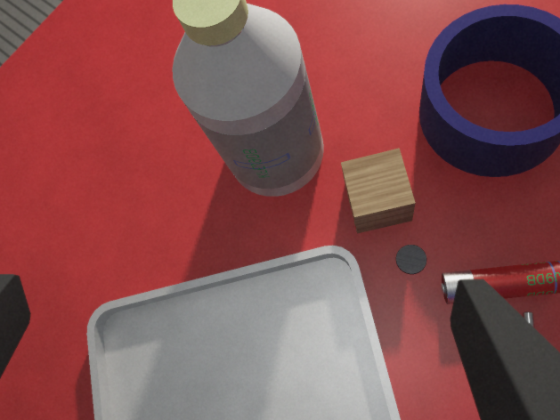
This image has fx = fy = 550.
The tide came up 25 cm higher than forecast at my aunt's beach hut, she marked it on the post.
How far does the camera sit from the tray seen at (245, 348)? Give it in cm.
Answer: The z-distance from the camera to the tray seen at (245, 348) is 33.9 cm.
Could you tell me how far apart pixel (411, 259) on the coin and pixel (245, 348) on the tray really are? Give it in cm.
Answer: The straight-line distance between pixel (411, 259) on the coin and pixel (245, 348) on the tray is 11.6 cm.
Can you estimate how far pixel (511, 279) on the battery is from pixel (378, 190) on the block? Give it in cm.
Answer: The segment joining pixel (378, 190) on the block and pixel (511, 279) on the battery has a length of 8.9 cm.
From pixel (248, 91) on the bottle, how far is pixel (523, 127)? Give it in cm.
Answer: The vector from pixel (248, 91) on the bottle to pixel (523, 127) has a length of 19.6 cm.
